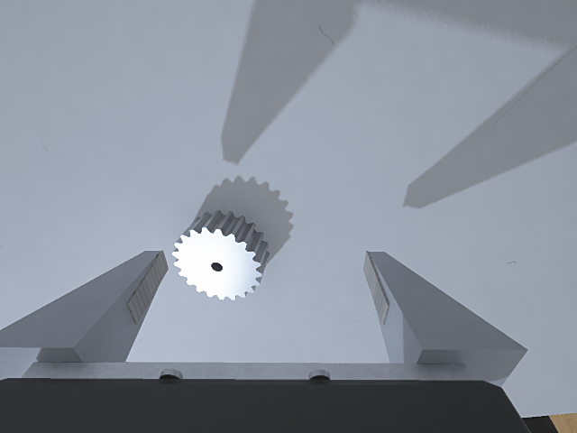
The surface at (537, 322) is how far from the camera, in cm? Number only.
13.9
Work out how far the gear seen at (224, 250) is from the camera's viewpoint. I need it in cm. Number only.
12.6
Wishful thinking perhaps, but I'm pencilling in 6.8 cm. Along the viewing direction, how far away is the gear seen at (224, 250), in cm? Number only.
12.6
